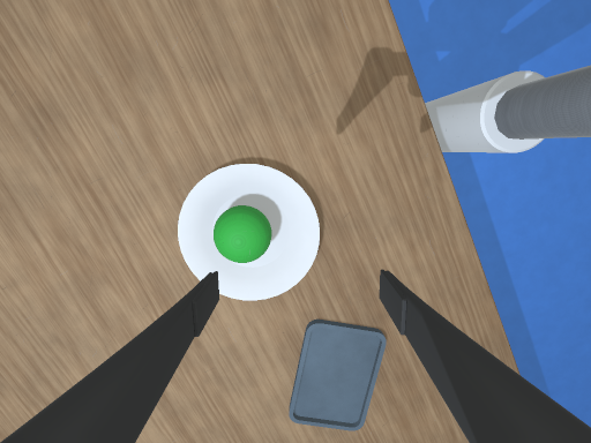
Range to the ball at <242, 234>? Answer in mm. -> 335mm
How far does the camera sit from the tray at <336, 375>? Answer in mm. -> 452mm
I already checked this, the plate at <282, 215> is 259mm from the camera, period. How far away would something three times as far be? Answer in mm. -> 777mm
